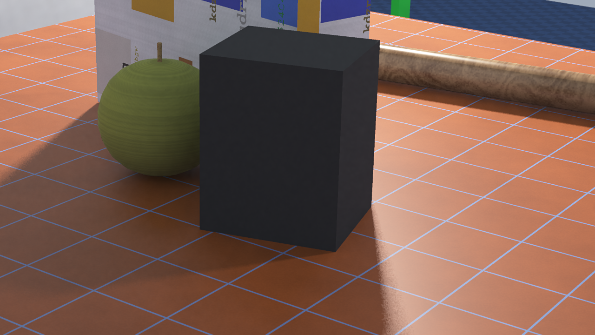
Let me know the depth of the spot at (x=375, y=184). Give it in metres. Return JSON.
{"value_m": 0.642}

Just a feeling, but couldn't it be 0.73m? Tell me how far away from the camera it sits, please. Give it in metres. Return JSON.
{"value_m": 0.642}

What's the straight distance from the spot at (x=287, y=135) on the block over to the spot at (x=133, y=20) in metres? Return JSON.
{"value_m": 0.207}

